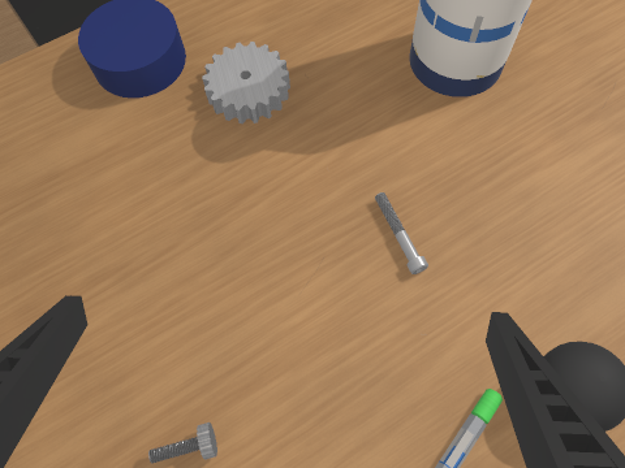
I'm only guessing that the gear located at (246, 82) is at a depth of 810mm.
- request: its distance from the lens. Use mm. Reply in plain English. Its depth is about 310mm.
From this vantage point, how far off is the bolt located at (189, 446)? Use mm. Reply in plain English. The camera is 236mm from the bolt located at (189, 446).
